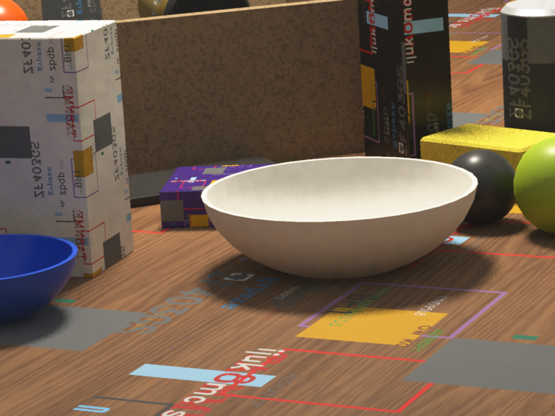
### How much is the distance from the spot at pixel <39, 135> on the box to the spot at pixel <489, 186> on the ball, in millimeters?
294

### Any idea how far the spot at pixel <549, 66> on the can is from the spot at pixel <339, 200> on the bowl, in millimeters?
209

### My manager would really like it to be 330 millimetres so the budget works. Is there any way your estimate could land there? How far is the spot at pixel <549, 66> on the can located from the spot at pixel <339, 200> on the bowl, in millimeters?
209

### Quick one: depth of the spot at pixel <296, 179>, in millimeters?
1425

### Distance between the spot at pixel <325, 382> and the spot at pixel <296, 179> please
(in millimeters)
315

